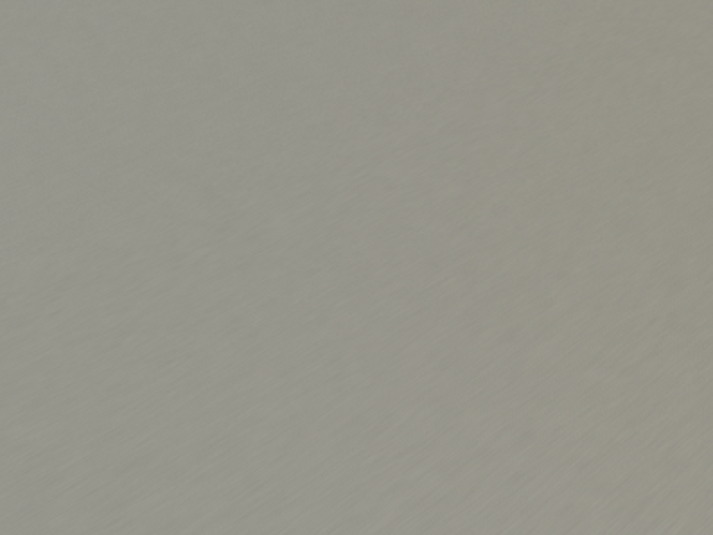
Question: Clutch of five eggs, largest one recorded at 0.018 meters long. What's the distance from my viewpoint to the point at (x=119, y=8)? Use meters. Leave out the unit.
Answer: 1.737

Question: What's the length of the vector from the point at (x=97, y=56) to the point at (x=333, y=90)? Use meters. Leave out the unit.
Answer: 0.236

